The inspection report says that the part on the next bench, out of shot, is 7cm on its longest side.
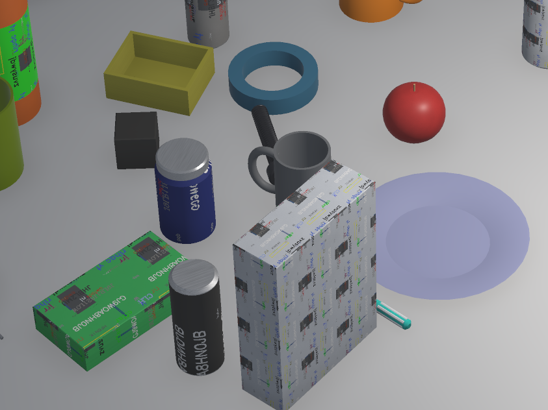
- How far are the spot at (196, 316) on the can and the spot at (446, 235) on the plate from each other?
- 36cm
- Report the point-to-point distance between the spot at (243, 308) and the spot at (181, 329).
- 10cm
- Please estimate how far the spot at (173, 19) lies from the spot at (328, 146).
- 42cm
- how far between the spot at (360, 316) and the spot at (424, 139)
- 32cm
